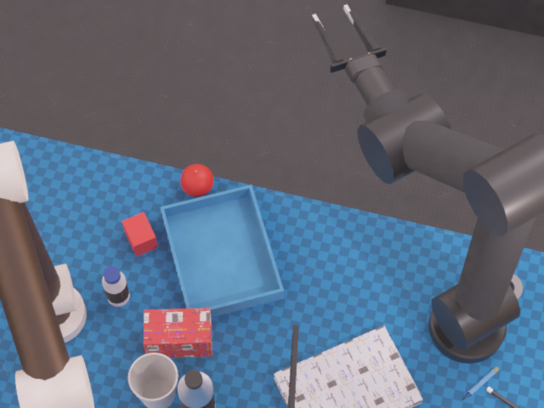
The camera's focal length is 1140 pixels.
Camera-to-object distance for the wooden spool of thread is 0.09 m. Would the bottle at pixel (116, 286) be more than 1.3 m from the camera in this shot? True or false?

True.

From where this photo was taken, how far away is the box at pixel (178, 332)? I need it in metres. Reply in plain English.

It's about 2.03 m away.

